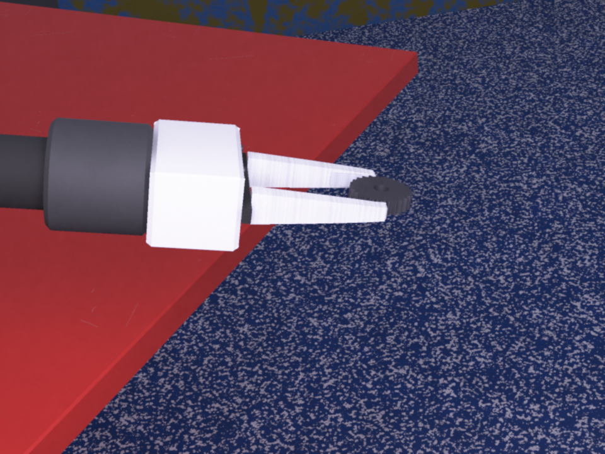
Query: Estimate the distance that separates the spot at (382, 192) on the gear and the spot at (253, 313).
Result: The spot at (382, 192) on the gear and the spot at (253, 313) are 149.8cm apart.
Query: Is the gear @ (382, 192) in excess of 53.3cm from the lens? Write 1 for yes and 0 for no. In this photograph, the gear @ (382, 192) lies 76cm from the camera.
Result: 1
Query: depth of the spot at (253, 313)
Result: The spot at (253, 313) is at a depth of 233.1cm.
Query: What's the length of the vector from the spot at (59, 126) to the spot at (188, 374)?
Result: Straight-line distance, the spot at (59, 126) to the spot at (188, 374): 150.1cm.
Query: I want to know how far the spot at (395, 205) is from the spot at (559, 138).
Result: Between the spot at (395, 205) and the spot at (559, 138), the distance is 220.1cm.
